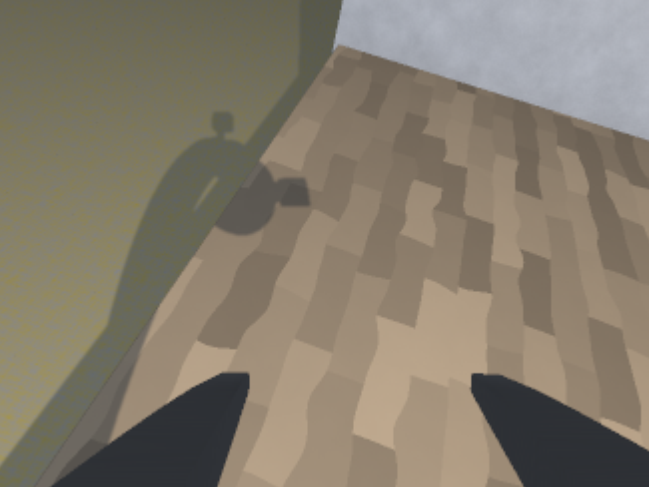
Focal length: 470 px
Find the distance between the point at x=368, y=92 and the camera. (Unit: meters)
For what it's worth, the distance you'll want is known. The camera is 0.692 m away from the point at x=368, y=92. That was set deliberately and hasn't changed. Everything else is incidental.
The depth is 0.692 m.

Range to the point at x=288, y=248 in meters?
Depth: 0.446 m.

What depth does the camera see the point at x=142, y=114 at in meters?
1.338 m from the camera.

